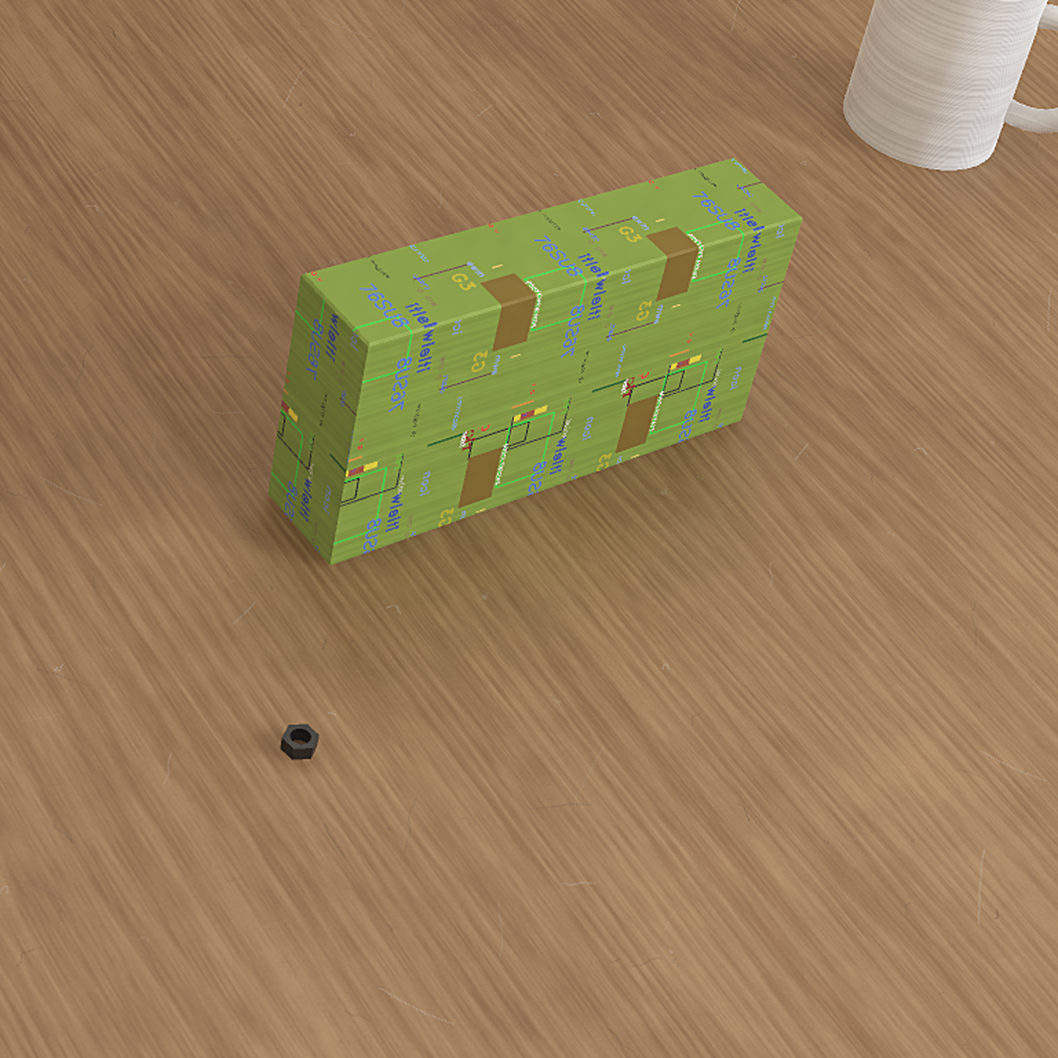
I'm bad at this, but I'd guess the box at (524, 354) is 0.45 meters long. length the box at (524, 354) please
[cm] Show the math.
Distance ≈ 82.4 cm
Endpoints: (276, 434), (791, 252)
Size in pixels = √((791 − 276)² + (434 − 252)²) = 546 px
Focal length ≈ 2510 px
True size = distance × size in pixels ÷ focal length = 82.4 × 546 ÷ 2510 = 17.9 cm
